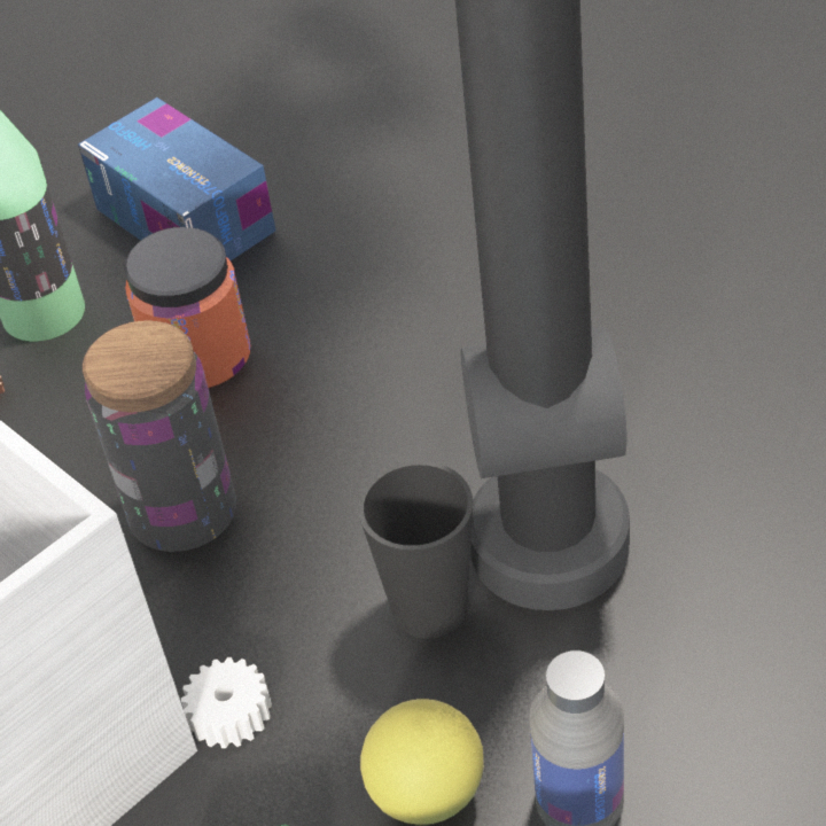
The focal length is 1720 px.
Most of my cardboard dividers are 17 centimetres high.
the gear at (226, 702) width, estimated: 5 centimetres
